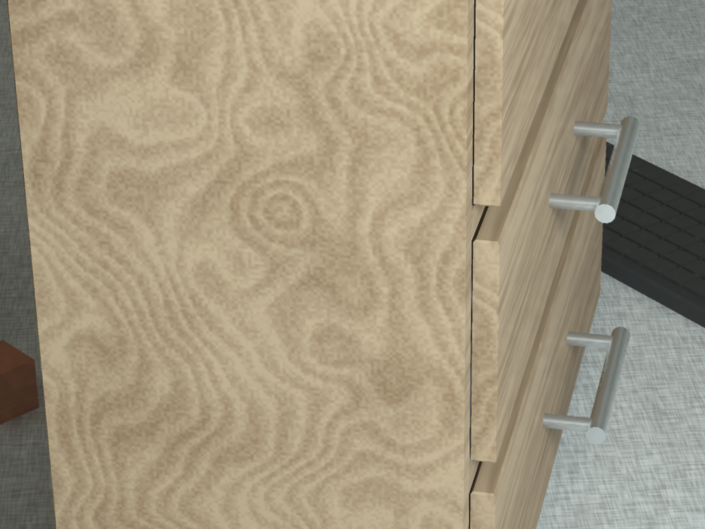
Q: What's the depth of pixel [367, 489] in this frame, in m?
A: 1.063 m
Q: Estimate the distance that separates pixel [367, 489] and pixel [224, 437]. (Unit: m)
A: 0.072 m
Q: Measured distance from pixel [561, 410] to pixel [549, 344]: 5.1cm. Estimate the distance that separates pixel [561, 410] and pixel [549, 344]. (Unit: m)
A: 0.051 m
